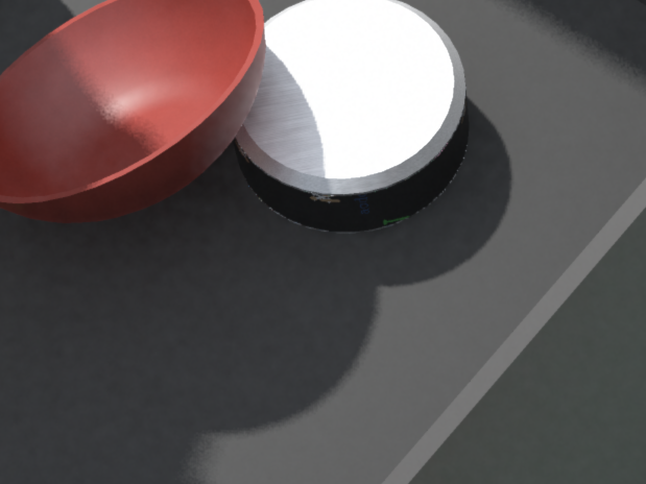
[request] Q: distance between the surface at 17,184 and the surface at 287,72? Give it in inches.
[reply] 4
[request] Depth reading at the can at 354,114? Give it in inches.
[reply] 37.6
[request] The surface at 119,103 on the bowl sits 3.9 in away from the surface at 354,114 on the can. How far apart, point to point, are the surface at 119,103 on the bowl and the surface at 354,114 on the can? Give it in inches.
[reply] 3.9
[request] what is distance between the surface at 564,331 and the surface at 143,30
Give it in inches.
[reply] 13.5
